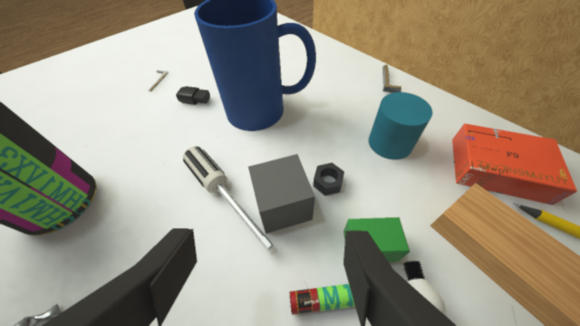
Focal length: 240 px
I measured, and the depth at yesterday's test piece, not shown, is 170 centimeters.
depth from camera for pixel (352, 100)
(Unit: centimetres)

Measured from the camera, pixel (352, 100) is 30.3 centimeters away.

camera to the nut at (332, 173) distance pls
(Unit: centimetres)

The camera is separated from the nut at (332, 173) by 23.3 centimeters.

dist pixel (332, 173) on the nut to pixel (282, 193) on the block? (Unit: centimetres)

The Euclidean distance from pixel (332, 173) on the nut to pixel (282, 193) on the block measures 7.1 centimeters.

